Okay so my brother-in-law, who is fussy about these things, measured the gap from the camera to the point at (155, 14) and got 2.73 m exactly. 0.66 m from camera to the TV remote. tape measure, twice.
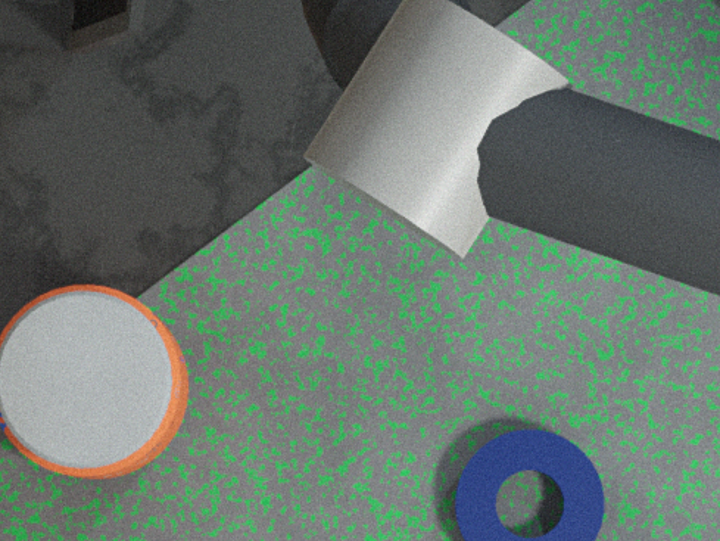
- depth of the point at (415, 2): 2.27 m
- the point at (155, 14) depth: 2.73 m
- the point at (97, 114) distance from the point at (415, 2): 0.48 m
